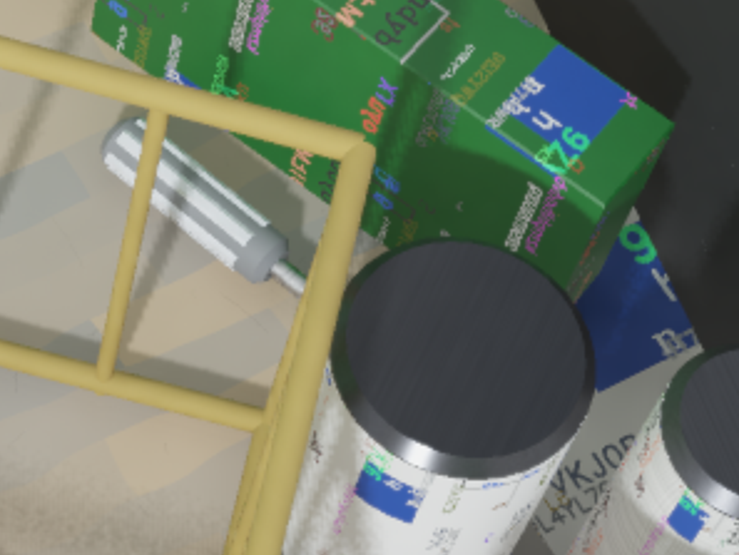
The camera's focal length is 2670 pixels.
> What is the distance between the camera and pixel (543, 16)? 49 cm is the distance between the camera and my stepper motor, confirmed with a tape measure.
Approximately 91.5 cm.
